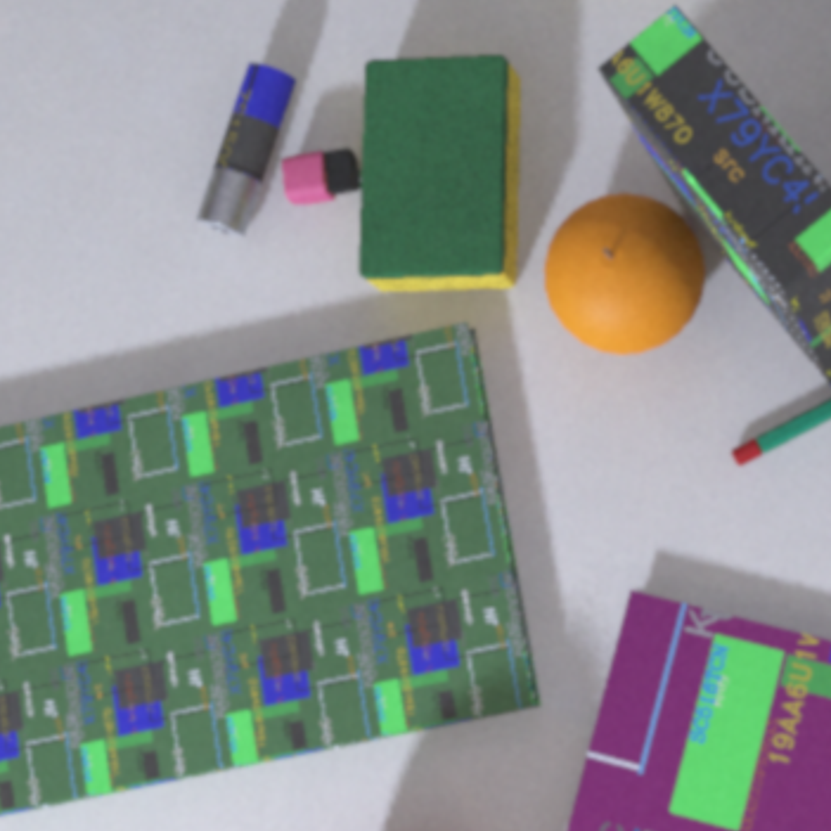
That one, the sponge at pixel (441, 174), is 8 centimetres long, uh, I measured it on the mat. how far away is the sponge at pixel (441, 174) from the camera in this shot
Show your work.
Real span ≈ 8.0 cm (as stated)
Endpoints: (437, 291), (442, 59)
Apparent span = √((442 - 437)² + (291 - 59)²) = 232 px
Focal length ≈ 2270 px
Depth = focal length × real span / apparent span = 2270 × 8.0 / 232 = 78.3 cm
